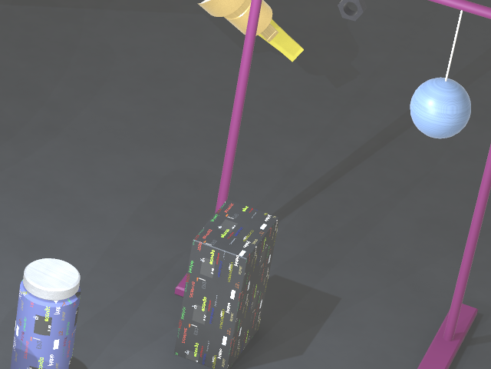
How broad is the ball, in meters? 0.06 m or so.
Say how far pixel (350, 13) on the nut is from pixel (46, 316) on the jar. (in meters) ~0.47 m
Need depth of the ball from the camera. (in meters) That's 2.35 m.
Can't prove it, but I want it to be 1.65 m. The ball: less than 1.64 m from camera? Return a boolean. false
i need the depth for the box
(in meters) Somewhere near 2.37 m.
